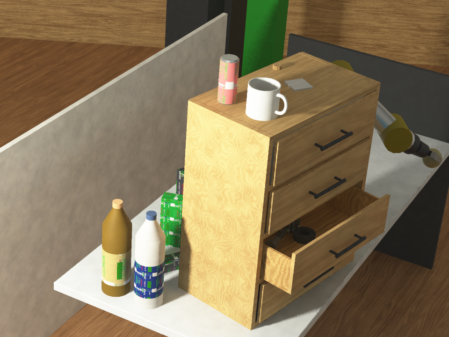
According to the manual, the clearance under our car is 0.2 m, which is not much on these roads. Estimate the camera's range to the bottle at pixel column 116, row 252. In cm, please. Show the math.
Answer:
Real size: about 8.5 cm
Endpoints: (102, 247), (131, 248)
Apparent size = sqrt((131 - 102)^2 + (248 - 247)^2) = 29 px
Focal length: about 1060 px
Depth = focal length * real size / apparent size = 1060 * 8.5 / 29 = 310.7 cm
